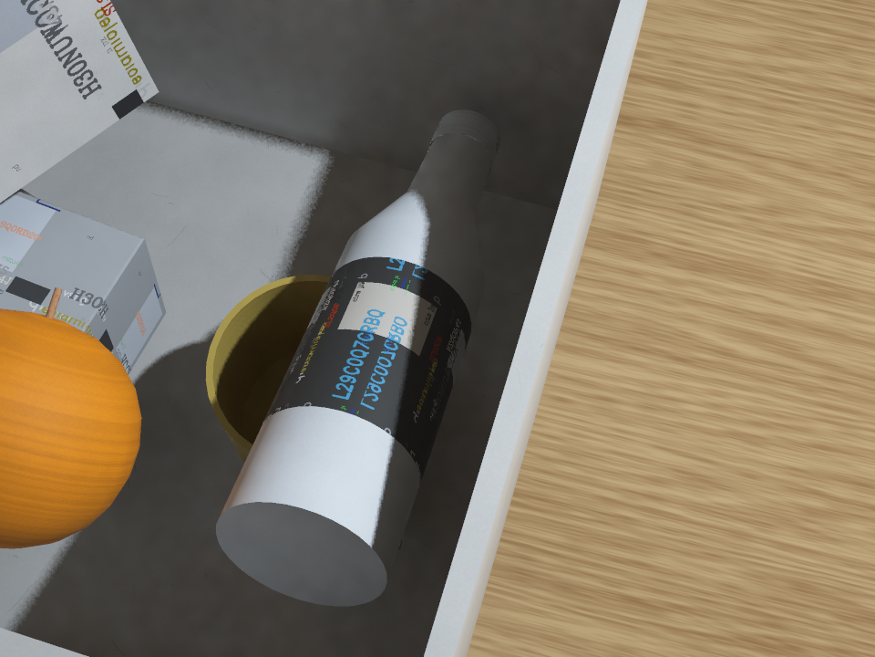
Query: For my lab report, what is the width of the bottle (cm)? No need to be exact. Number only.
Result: 6
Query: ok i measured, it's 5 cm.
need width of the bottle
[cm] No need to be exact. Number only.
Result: 5
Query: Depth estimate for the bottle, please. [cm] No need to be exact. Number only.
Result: 35
